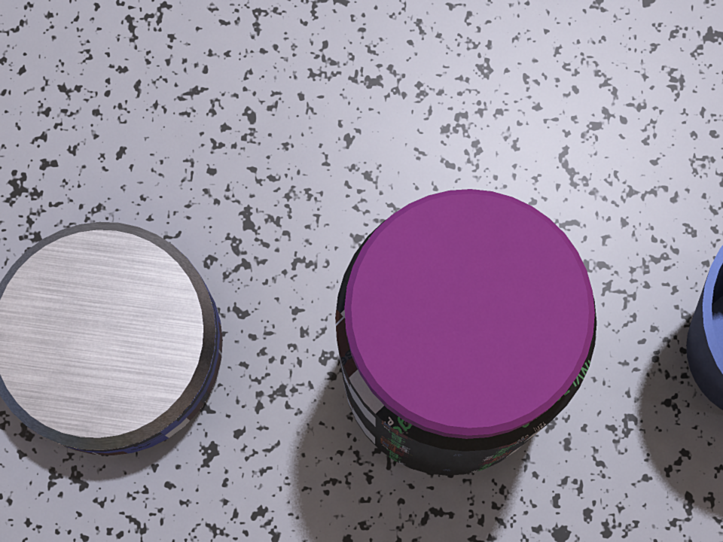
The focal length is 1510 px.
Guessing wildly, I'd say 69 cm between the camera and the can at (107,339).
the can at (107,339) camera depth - 55.1 cm
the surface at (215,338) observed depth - 55.7 cm
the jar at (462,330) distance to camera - 44 cm
